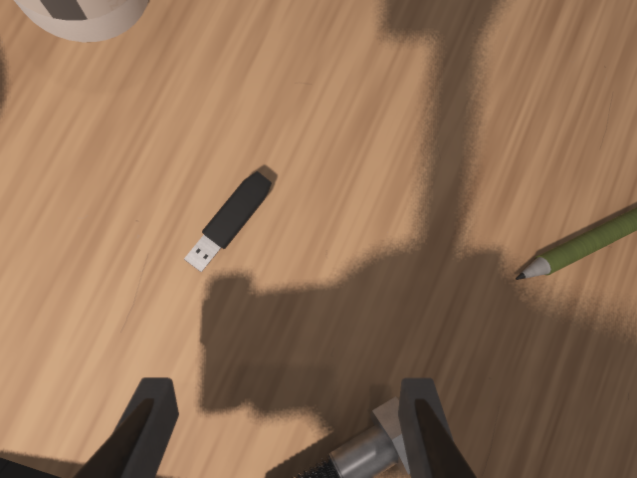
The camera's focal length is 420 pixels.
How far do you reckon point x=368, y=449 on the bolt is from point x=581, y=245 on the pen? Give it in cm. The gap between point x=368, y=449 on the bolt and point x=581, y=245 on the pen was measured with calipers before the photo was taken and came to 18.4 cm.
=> 18.4 cm
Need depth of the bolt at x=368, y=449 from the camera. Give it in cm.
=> 21.9 cm
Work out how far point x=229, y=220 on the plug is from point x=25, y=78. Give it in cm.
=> 12.9 cm
